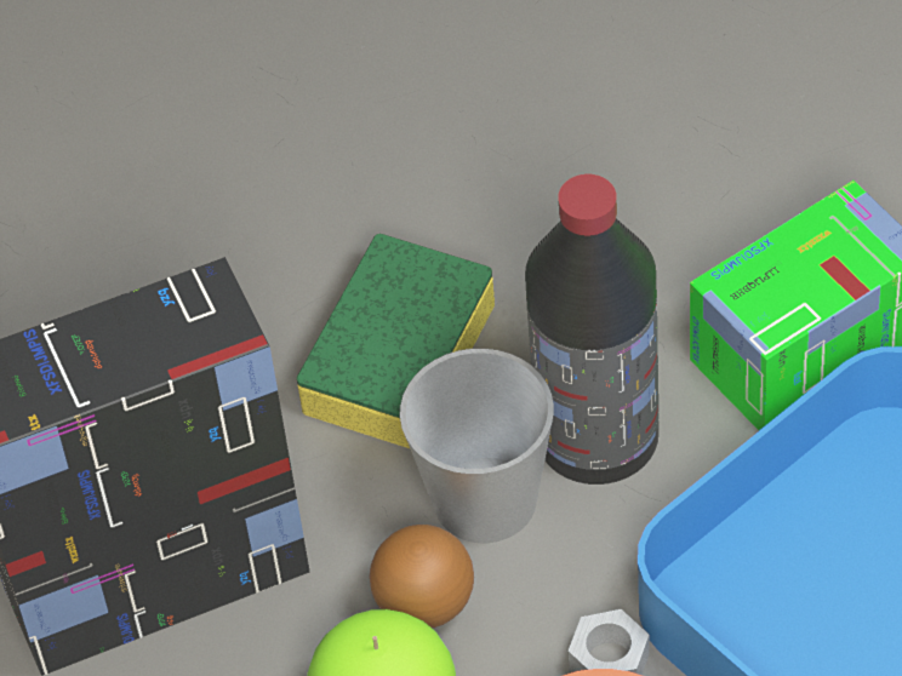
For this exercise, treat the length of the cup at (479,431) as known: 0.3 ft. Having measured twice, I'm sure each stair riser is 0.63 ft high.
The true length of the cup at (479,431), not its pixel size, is 0.3 ft.
